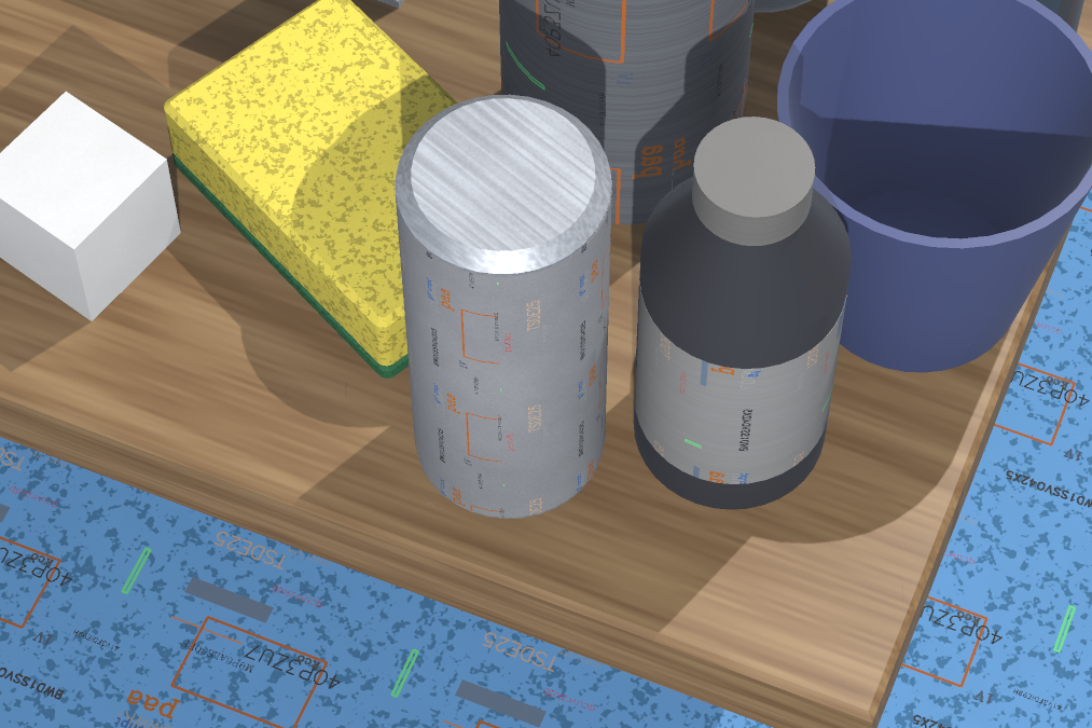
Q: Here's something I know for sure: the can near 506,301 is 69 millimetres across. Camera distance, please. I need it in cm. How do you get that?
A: True size = 6.9 cm (as stated)
Opposite edges: (404, 306), (608, 306)
Size in the image = 608 − 404 = 204 px
Focal length ≈ 3060 px
Depth = focal length × true size ÷ size in the image = 3060 × 6.9 ÷ 204 = 103.5 cm
